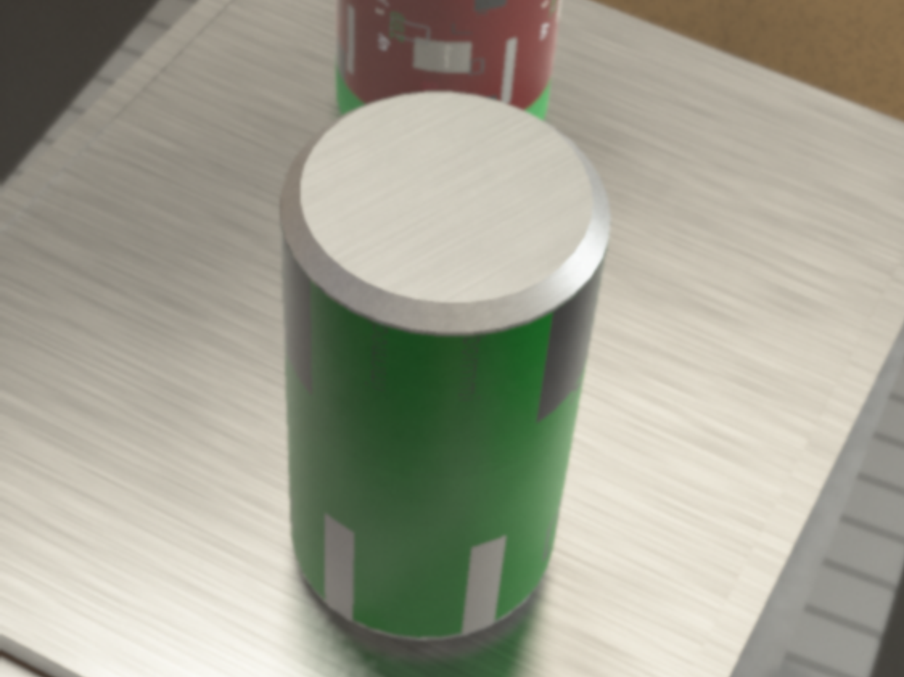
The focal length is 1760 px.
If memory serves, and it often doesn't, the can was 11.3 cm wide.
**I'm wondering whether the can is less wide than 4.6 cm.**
nope

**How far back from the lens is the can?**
33.6 cm

